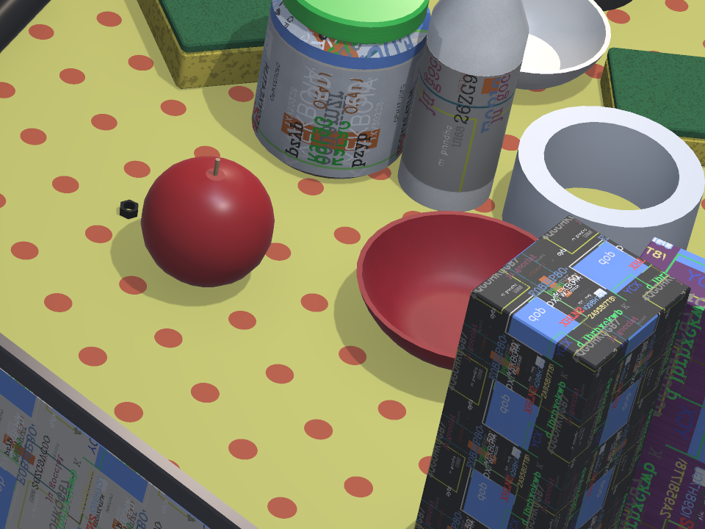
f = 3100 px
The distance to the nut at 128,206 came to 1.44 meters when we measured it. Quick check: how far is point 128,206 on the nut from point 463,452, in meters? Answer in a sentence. Taking depth into account, point 128,206 on the nut and point 463,452 are 0.28 meters apart.
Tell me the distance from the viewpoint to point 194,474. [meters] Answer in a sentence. The depth at point 194,474 is 1.32 meters.
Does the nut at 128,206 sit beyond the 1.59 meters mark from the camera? No
